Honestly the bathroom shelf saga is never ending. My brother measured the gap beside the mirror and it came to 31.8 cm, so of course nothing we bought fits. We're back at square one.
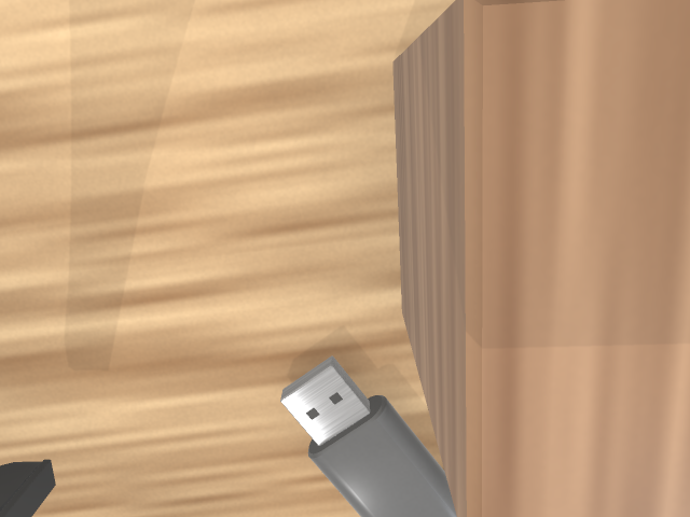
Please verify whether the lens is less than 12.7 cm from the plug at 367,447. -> Yep.
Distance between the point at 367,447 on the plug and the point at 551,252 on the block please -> 7.3 cm.
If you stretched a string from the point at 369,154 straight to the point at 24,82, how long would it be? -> 5.9 cm.
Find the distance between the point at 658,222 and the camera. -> 3.9 cm.
